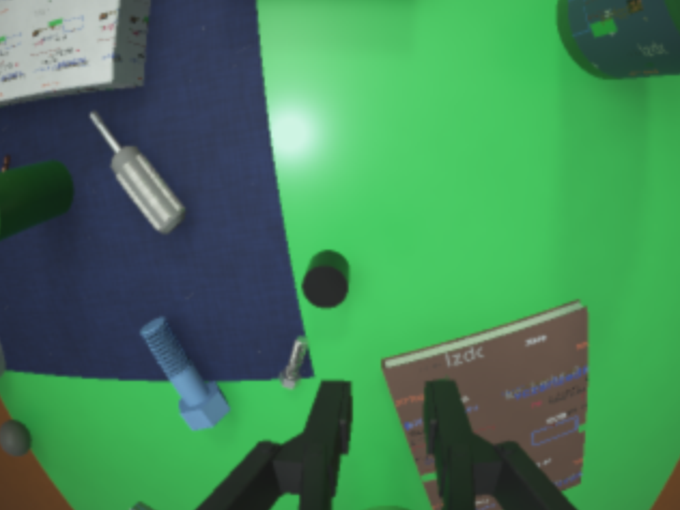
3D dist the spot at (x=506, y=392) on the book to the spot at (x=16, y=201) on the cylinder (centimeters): 32
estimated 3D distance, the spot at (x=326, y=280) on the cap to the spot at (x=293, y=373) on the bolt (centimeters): 8
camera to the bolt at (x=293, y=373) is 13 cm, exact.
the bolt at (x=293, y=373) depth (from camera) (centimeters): 13
